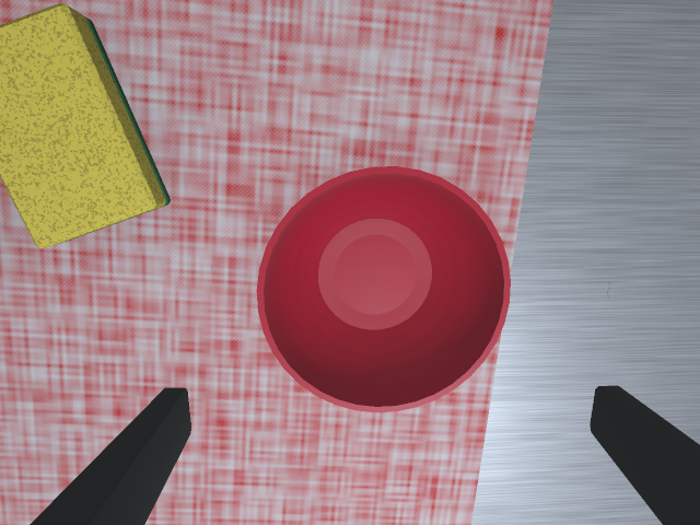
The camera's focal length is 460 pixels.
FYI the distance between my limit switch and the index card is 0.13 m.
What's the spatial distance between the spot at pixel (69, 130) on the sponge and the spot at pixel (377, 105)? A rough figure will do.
0.14 m

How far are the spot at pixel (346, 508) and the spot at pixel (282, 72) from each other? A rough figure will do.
0.25 m

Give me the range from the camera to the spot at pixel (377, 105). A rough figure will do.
0.23 m

